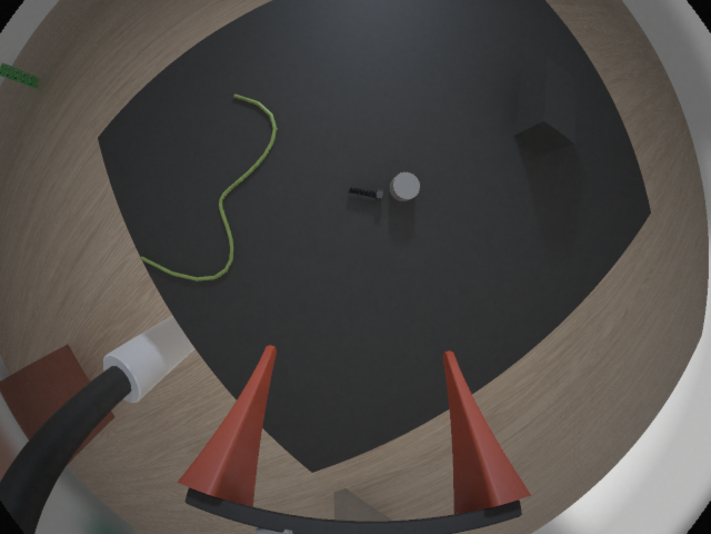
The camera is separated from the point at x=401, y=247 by 28.6 cm.
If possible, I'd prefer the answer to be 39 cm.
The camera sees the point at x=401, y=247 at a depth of 28.6 cm.
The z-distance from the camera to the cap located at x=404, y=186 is 25.6 cm.
